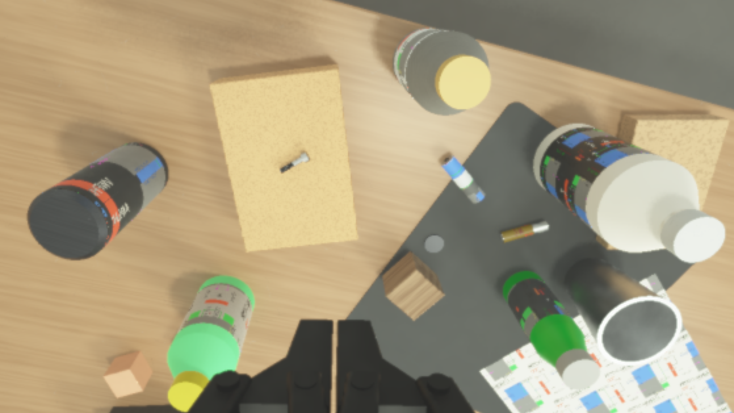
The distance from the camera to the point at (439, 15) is 1.07 m.
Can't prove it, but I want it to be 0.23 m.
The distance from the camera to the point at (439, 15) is 1.07 m.
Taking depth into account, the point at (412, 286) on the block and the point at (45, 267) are 0.37 m apart.
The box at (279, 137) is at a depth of 0.39 m.
